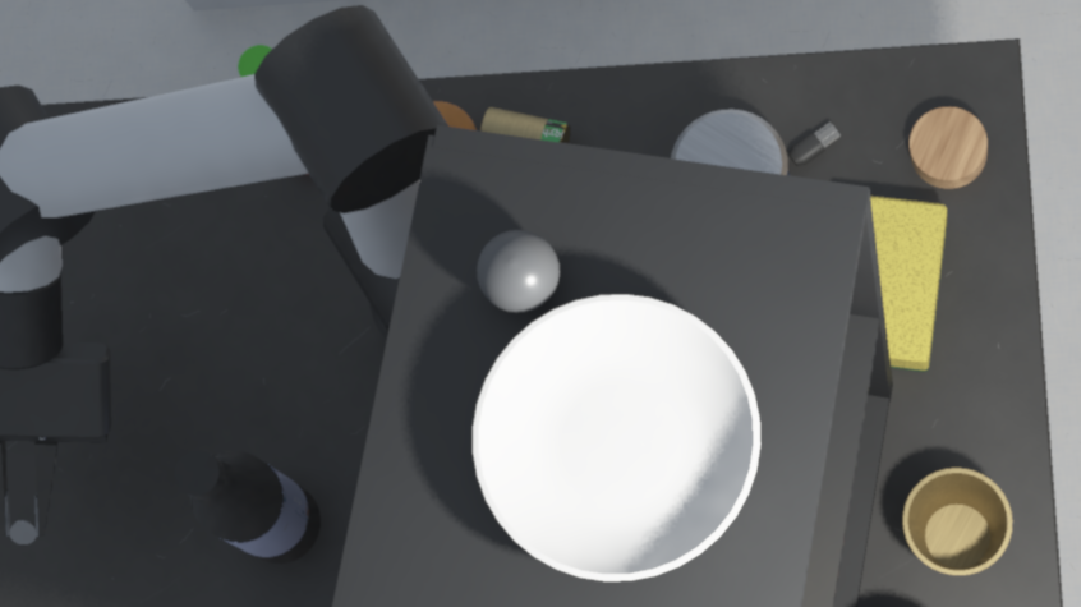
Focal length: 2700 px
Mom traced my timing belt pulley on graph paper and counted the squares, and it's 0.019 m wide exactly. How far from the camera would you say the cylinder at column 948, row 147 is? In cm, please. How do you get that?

Actual size ≈ 5.4 cm
Endpoints: (910, 148), (987, 148)
Size in pixels = 987 − 910 = 77 px
Depth = focal length × actual size / size in pixels = 2700 × 5.4 / 77 = 189.4 cm
